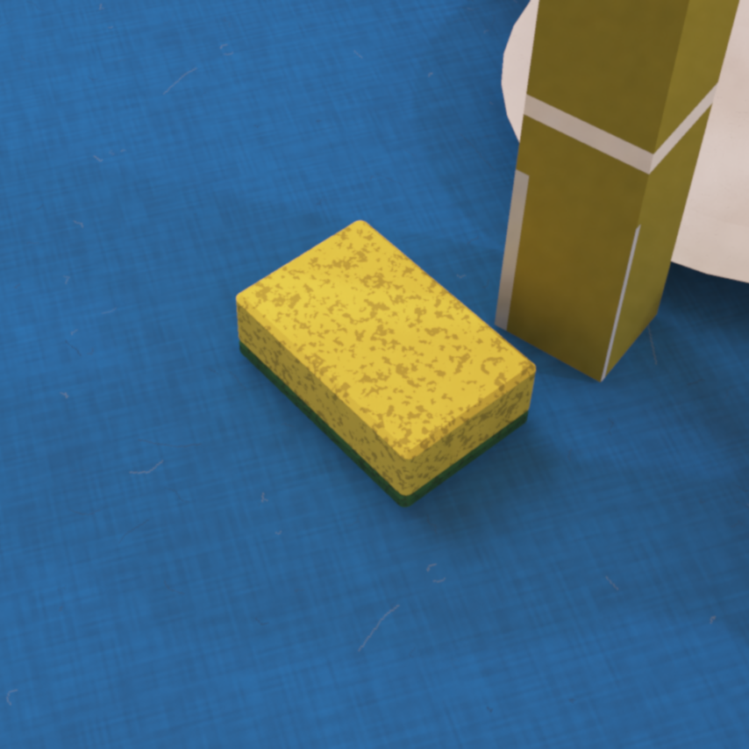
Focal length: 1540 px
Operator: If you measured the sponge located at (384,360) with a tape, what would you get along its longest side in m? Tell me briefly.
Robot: close to 0.09 m
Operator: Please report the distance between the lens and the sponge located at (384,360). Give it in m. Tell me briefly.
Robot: I'd say 0.5 m.
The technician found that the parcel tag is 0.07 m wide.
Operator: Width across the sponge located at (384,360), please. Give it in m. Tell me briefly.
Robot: Maybe 0.06 m.
